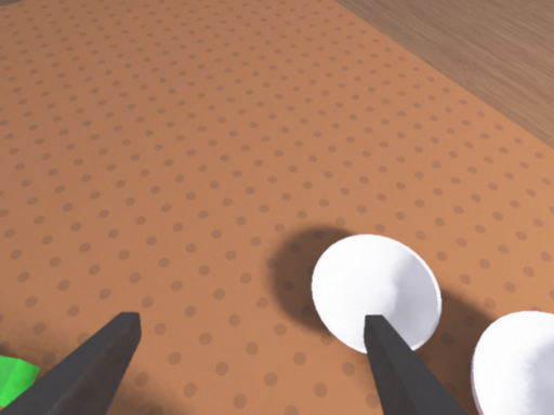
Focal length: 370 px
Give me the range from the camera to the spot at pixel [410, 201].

489 millimetres.

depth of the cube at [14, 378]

334 millimetres.

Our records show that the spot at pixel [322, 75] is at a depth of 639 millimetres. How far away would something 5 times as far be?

3195 millimetres.

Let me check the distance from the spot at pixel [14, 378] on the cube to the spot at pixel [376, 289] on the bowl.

359 millimetres.

